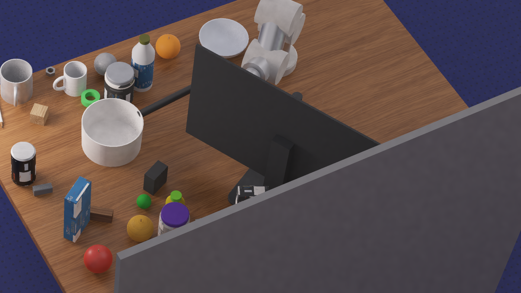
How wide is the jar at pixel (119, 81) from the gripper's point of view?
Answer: 8 cm
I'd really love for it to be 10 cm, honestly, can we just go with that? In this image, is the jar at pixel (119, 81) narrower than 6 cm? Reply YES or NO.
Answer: NO
